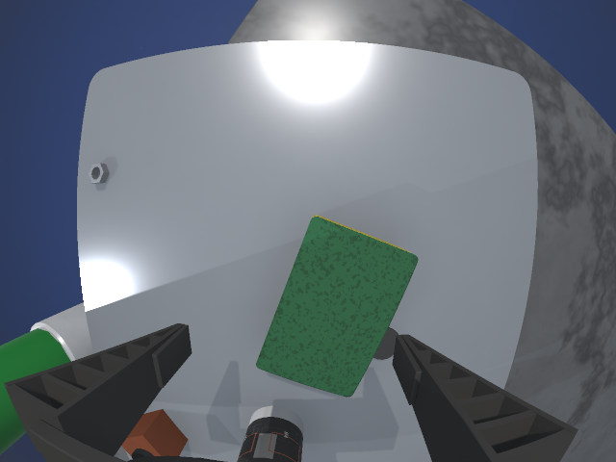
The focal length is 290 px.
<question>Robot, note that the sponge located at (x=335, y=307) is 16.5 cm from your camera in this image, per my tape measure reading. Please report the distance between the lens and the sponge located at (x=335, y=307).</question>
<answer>That's given as 16.5 cm.</answer>
